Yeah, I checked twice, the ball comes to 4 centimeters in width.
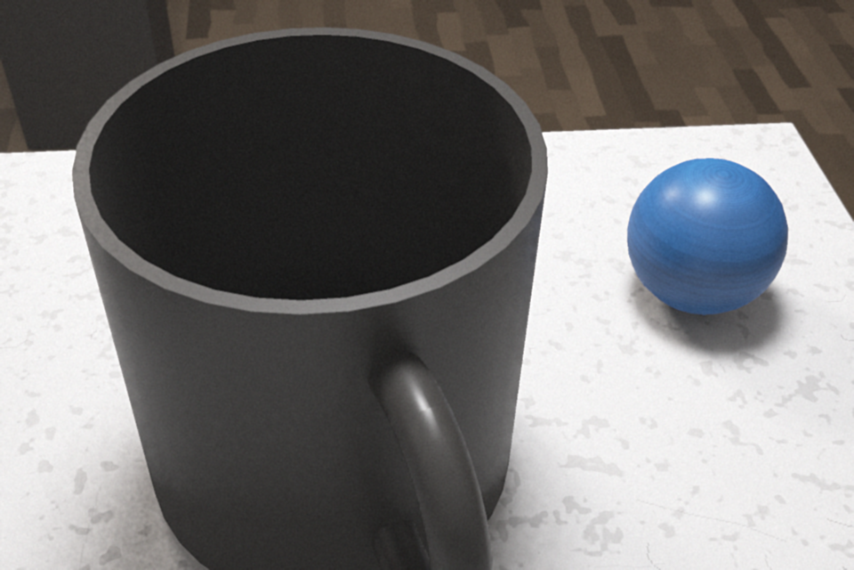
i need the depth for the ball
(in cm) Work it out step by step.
Real span = 4.0 cm, as given
Edge pixels: (626, 236), (787, 236)
Span in pixels = 787 - 626 = 161 px
Focal length ≈ 1020 px
Distance from the camera = focal length · real span / span in pixels = 1020 · 4.0 / 161 = 25.3 cm
